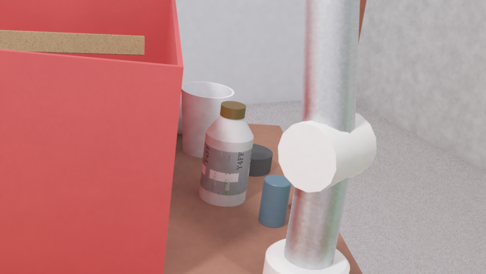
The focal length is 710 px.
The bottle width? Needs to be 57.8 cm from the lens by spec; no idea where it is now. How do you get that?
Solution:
Depth ~ 85.4 cm
Edges: (204, 150), (251, 156)
Span in pixels = sqrt((251 - 204)**2 + (156 - 150)**2) = 47 px
Actual span = depth * span in pixels / focal length = 85.4 * 47 / 710 = 5.7 cm
